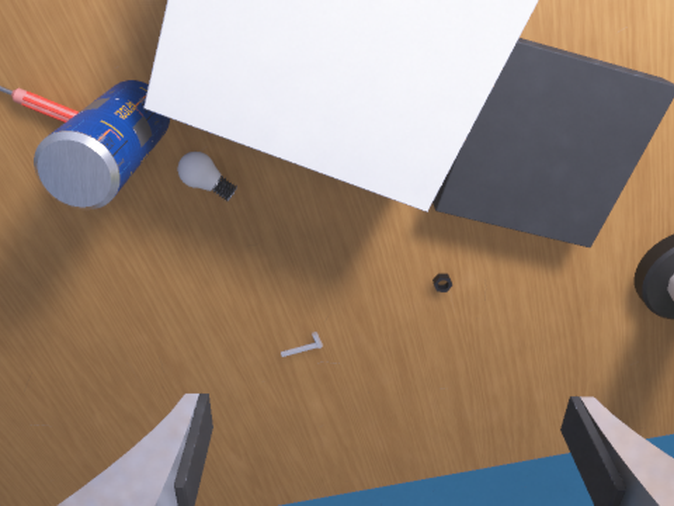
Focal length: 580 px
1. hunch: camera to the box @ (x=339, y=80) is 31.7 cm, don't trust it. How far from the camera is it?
36.7 cm
